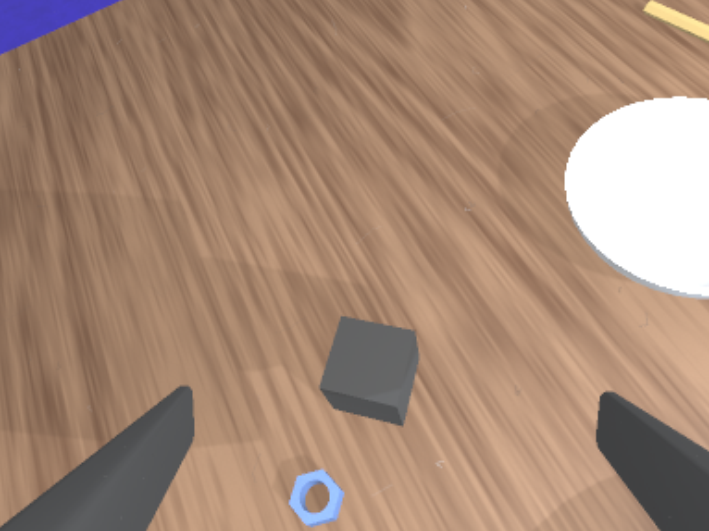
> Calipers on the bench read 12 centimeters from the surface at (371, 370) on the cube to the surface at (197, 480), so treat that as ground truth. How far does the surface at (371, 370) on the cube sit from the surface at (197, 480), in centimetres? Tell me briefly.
12 centimeters
